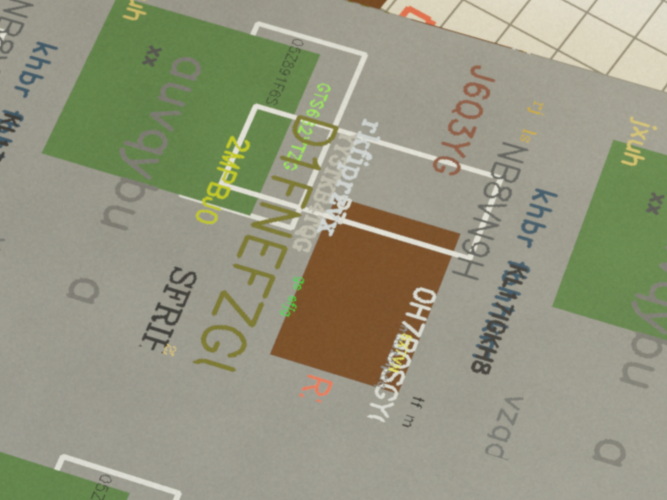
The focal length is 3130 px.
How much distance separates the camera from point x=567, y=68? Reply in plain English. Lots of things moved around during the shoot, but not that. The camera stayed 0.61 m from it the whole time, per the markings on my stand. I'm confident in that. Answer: Point x=567, y=68 is at a depth of 0.61 m.
